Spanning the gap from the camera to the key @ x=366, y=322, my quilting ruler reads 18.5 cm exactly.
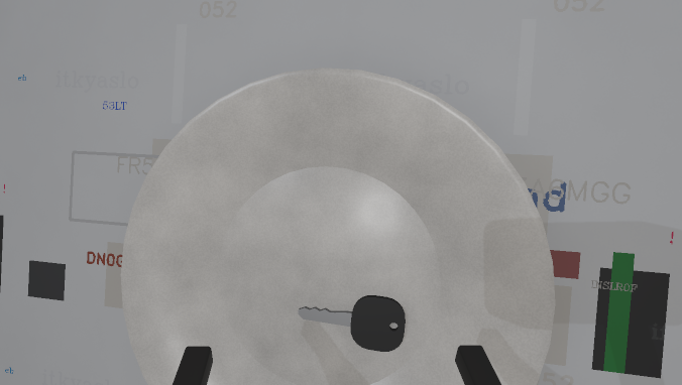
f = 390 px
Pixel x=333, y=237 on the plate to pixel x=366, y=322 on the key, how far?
I get 4.3 cm.
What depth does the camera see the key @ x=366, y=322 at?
It's 18.5 cm away.
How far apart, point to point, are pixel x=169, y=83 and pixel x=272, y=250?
10.7 cm
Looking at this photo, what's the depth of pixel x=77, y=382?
That's 21.3 cm.
